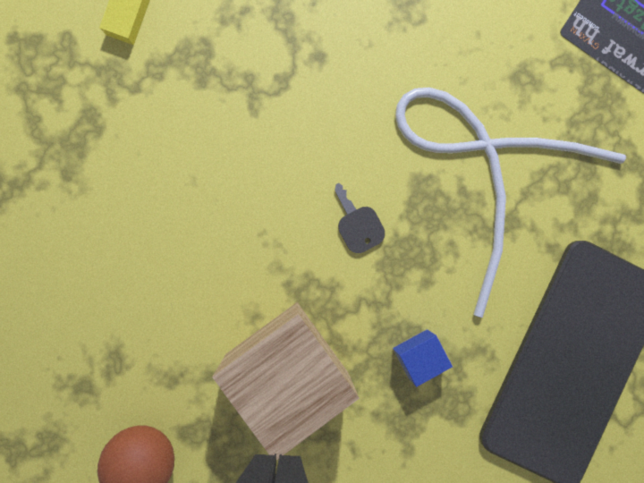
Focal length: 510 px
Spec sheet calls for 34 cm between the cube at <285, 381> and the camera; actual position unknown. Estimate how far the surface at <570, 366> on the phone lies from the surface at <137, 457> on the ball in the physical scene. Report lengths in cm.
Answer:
27 cm
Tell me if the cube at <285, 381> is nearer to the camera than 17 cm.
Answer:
no
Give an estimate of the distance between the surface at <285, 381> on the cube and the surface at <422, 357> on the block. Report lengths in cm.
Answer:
9 cm
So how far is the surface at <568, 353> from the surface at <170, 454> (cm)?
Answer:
25.6 cm
